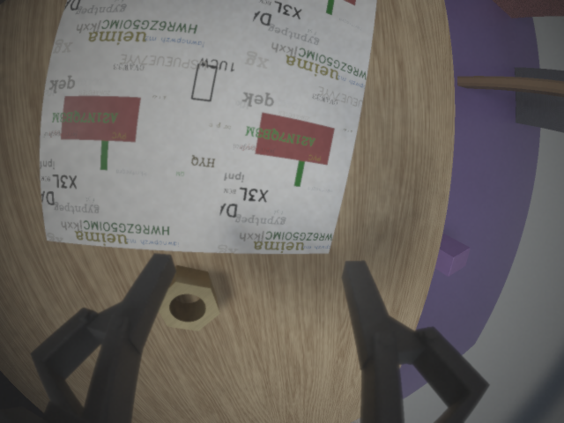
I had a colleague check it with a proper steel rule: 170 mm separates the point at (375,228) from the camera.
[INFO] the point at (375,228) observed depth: 170 mm.
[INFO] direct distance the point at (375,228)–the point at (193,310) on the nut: 132 mm.
